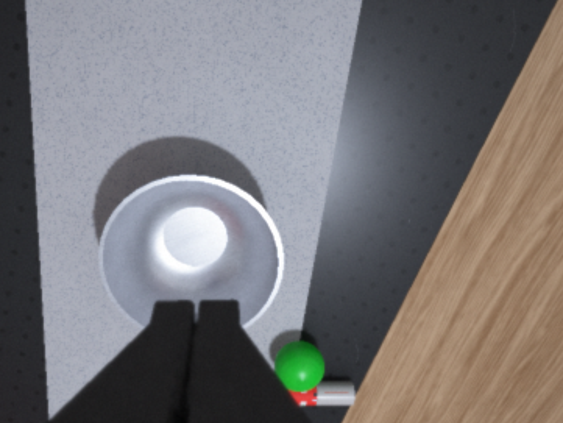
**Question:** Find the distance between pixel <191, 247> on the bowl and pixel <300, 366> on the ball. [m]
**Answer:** About 0.131 m

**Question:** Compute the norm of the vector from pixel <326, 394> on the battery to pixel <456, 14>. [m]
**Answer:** About 0.31 m

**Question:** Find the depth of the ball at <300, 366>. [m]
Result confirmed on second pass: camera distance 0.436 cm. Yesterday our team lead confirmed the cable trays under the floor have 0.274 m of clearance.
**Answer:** 0.436 cm can't be right. It looks like about 0.436 m.

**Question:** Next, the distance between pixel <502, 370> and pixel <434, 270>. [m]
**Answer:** About 0.338 m

